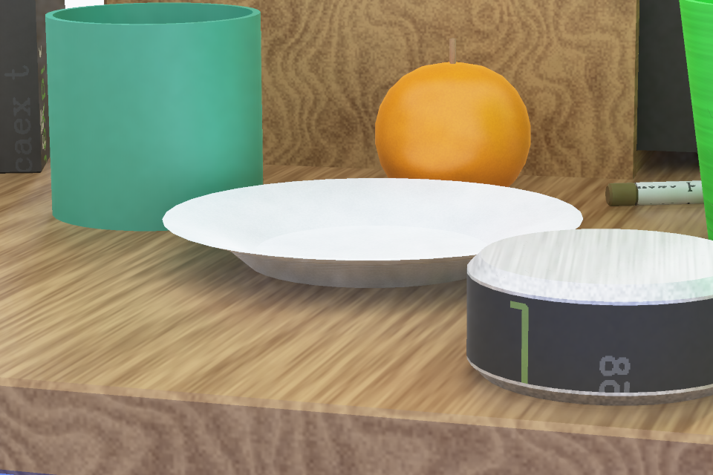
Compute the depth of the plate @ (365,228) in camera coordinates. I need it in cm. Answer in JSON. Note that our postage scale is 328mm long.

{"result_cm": 83.4}

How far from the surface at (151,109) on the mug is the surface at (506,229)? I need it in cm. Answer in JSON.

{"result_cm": 14.7}

